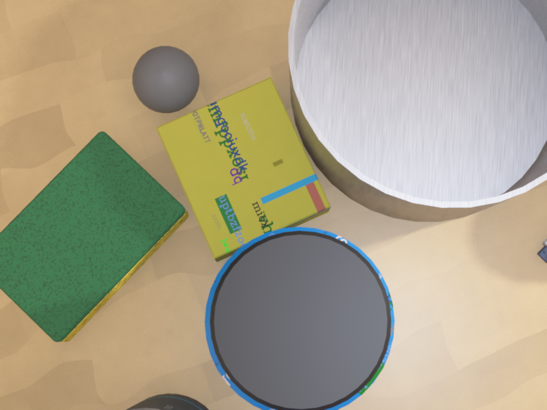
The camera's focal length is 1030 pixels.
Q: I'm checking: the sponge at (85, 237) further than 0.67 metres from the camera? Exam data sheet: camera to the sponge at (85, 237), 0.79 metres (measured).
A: Yep
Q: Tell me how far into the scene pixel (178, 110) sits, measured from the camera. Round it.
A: The camera is 0.82 metres from pixel (178, 110).
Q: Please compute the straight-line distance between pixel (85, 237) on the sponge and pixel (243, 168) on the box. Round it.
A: It comes to 0.13 metres.
